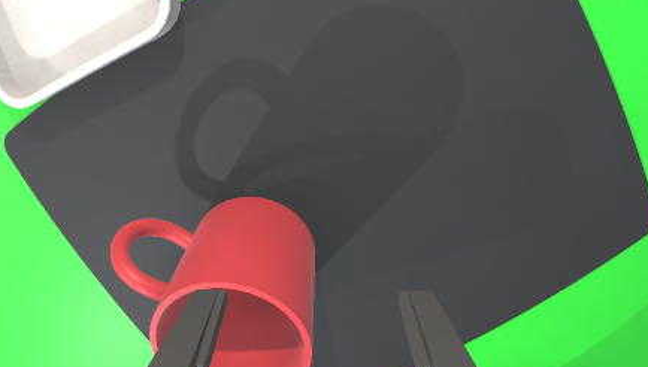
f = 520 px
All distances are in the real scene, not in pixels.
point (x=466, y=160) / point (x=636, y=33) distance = 5.4 in
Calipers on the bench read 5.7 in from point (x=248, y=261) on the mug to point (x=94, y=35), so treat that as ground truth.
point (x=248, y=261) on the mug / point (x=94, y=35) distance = 5.7 in
